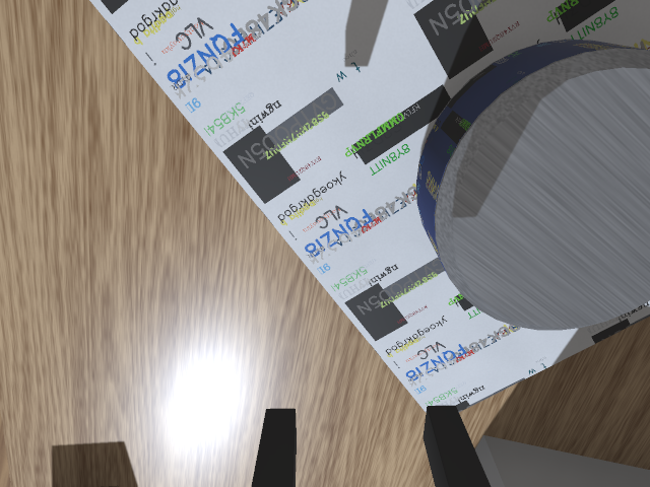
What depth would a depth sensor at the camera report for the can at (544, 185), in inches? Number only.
5.3
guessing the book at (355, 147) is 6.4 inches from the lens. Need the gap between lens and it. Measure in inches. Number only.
6.5
